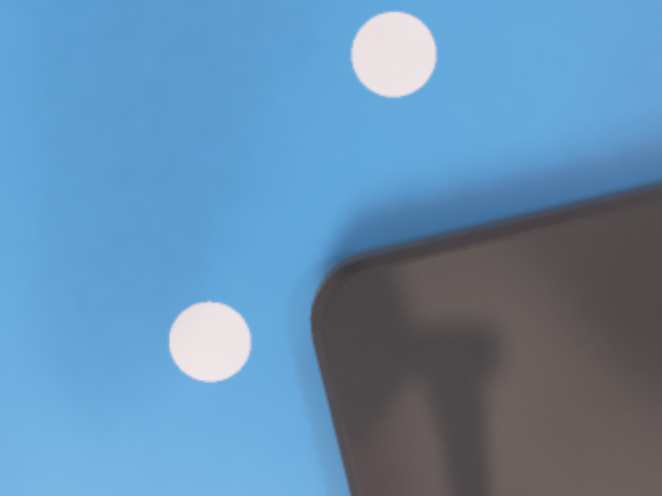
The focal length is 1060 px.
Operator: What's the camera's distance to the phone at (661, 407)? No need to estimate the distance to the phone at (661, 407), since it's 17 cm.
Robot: 17 cm
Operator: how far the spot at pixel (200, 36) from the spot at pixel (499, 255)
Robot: 5.8 cm
